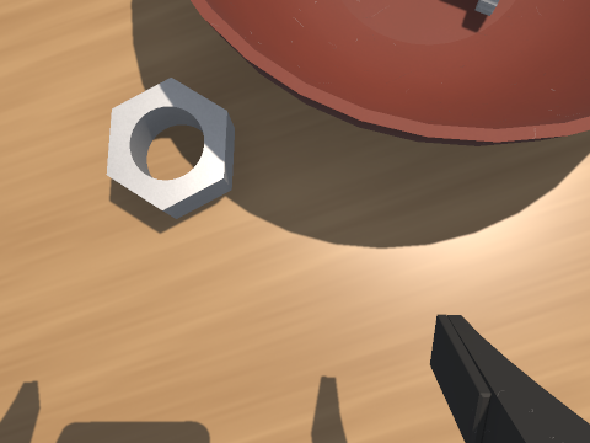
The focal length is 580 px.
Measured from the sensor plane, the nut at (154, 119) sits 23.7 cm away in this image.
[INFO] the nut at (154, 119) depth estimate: 23.7 cm
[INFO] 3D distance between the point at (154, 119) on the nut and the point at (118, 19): 5.9 cm
